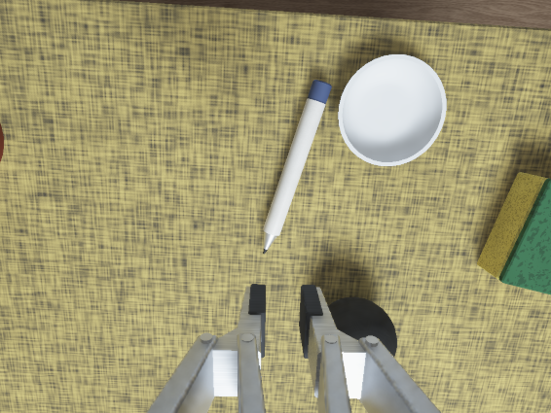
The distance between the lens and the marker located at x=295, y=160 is 29 cm.
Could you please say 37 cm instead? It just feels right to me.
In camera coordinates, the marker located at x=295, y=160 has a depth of 29 cm.
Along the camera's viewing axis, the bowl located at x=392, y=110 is 29 cm out.
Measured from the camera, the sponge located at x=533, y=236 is 29 cm away.
